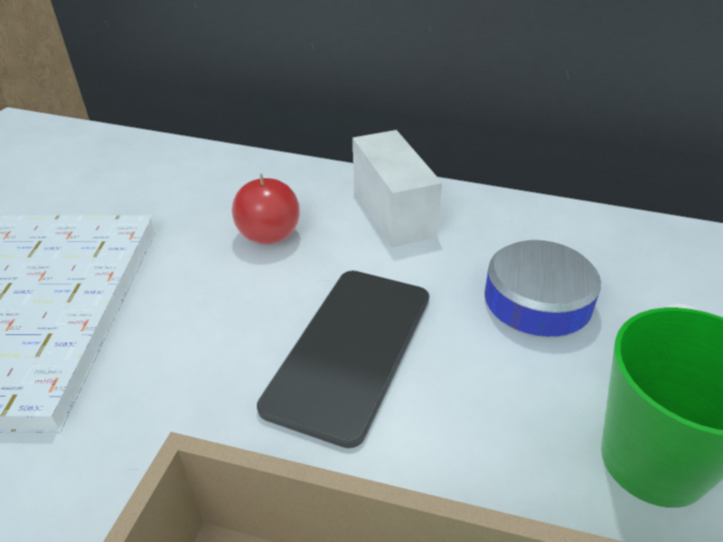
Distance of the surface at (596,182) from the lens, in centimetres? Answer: Approximately 73.5 centimeters.
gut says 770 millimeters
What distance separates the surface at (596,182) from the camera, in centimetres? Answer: Approximately 73.5 centimeters.
